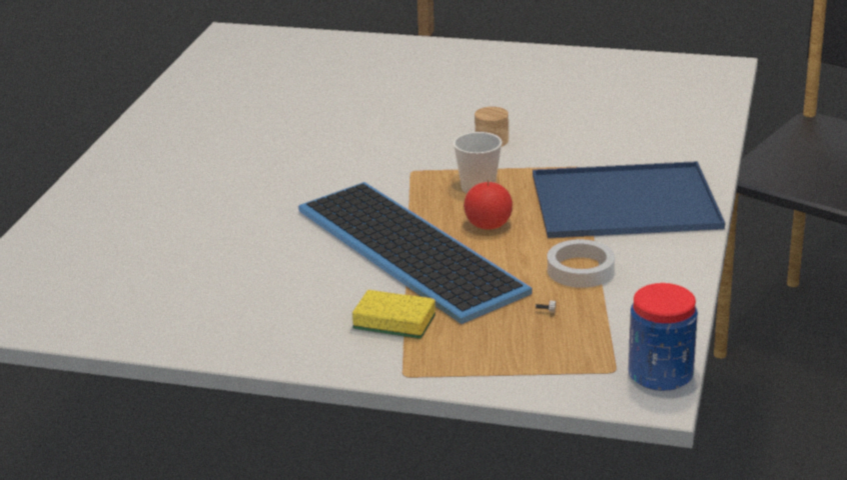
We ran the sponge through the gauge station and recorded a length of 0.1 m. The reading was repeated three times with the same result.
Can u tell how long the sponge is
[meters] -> 0.1 m
